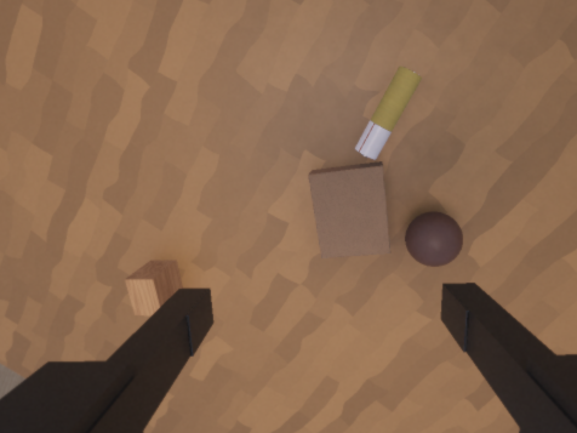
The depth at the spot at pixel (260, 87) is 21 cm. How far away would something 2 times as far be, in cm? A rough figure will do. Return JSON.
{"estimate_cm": 42}
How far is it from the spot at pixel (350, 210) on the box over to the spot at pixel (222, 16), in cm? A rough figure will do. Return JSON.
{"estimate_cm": 13}
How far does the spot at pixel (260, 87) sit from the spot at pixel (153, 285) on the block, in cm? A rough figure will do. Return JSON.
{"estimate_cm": 15}
